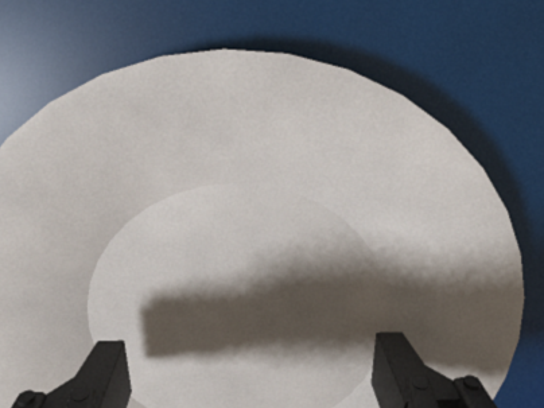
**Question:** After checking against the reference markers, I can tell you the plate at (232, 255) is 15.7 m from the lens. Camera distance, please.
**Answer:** Roughly 15.7 centimetres. The 15.7 m figure must have the wrong number or unit.

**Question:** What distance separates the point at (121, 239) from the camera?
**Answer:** It's about 15.4 centimetres away.

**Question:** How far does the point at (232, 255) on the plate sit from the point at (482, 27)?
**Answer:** Just about 10.7 centimetres.

